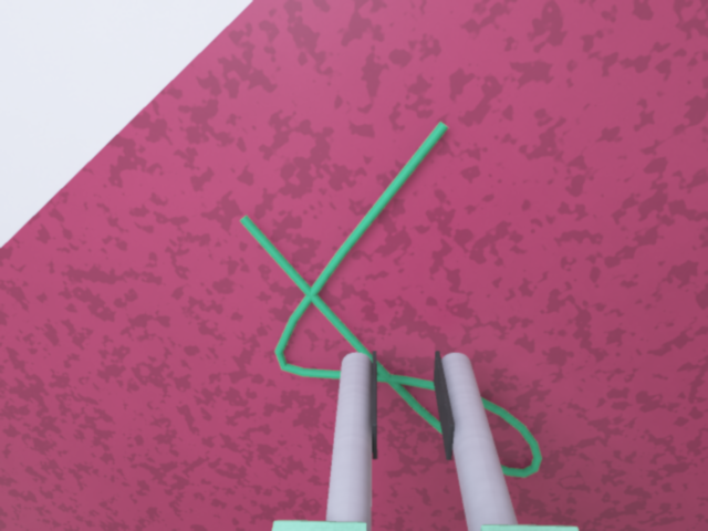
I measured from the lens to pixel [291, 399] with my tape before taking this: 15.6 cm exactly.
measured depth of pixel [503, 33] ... 10.6 cm.
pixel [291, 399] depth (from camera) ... 15.6 cm.
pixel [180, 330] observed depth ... 14.9 cm.
